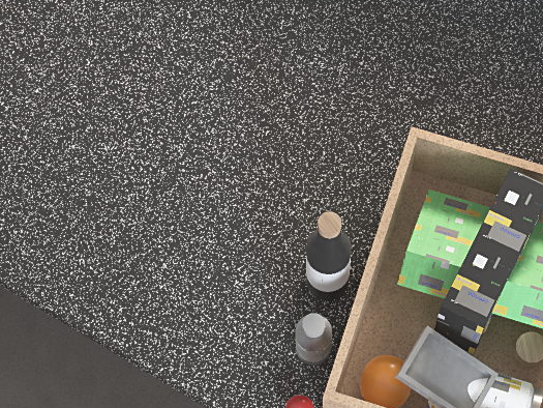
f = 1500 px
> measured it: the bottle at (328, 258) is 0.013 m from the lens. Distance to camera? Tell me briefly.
0.013 m can't be right. It looks like about 1.95 m.
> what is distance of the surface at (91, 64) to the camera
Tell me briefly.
That's 2.24 m.
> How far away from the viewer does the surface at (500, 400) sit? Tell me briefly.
Depth: 1.95 m.
